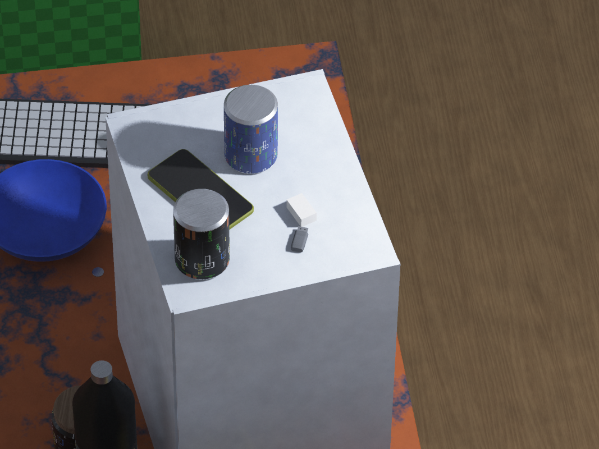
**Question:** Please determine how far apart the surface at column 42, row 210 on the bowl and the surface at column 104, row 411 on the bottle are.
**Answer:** roughly 0.64 meters

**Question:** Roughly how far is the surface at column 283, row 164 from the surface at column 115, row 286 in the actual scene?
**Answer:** roughly 0.46 meters

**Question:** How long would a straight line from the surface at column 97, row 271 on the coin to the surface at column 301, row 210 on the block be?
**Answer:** roughly 0.68 meters

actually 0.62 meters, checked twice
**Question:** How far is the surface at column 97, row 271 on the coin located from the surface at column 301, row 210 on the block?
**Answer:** 0.62 meters

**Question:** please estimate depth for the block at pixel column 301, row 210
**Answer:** roughly 3.9 meters

